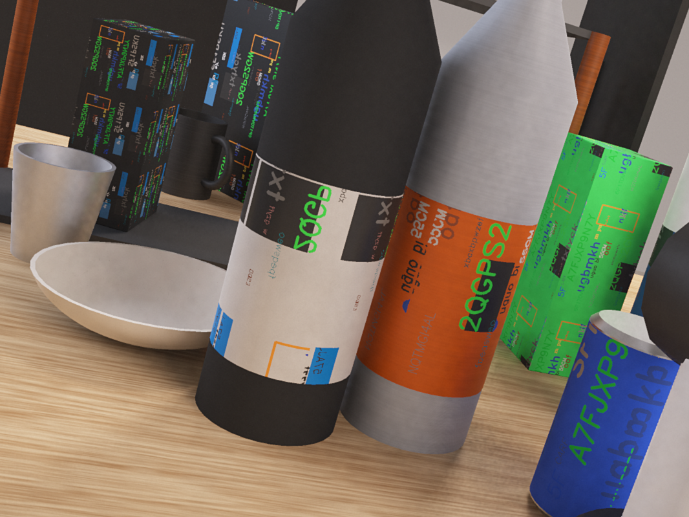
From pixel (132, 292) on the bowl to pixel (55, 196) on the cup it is 9 centimeters.
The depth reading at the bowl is 66.4 centimeters.
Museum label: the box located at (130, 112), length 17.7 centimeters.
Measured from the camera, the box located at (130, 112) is 76 centimeters away.
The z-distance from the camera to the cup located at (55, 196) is 64.7 centimeters.
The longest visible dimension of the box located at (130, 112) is 17.7 centimeters.
